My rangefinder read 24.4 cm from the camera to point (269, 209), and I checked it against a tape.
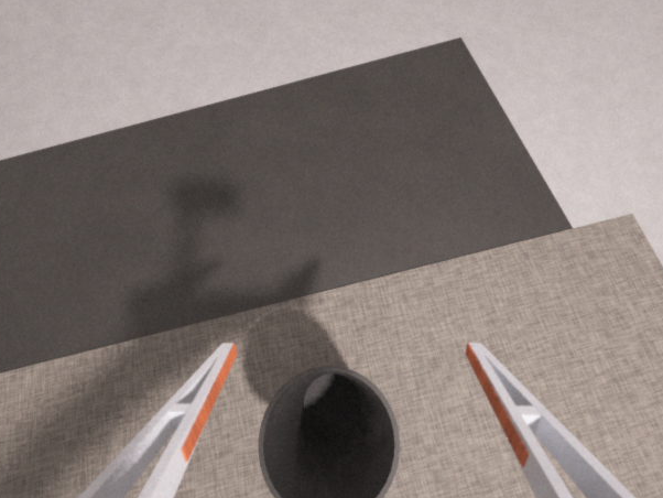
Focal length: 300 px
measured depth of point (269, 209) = 24.4 cm
